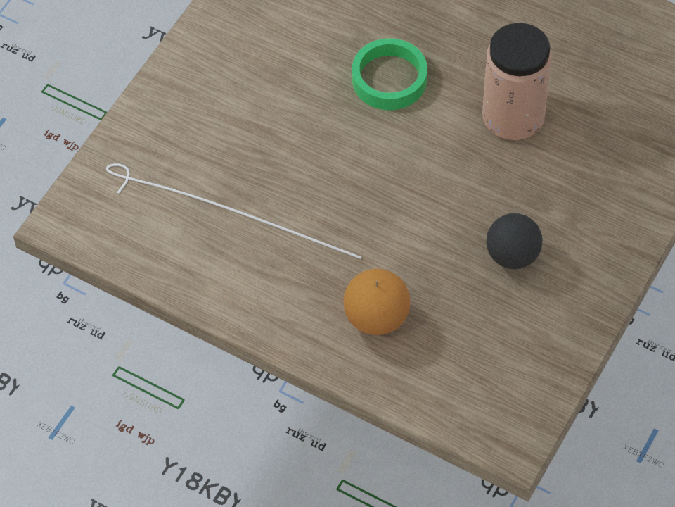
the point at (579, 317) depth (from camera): 2.48 m
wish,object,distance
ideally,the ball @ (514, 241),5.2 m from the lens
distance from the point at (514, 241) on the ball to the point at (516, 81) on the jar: 0.19 m
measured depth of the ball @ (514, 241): 2.47 m
